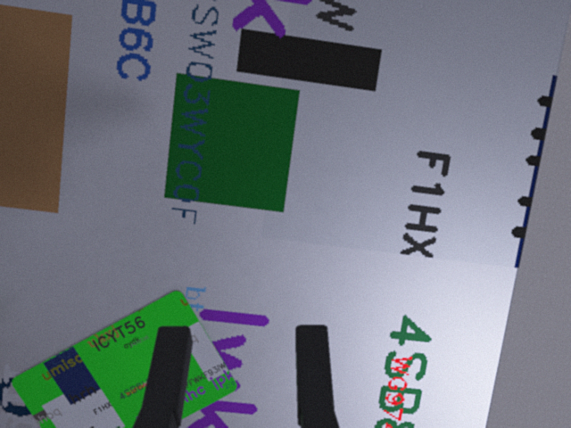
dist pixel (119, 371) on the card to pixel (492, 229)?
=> 17.8 centimeters
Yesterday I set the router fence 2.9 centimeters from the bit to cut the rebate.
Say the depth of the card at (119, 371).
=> 23.5 centimeters
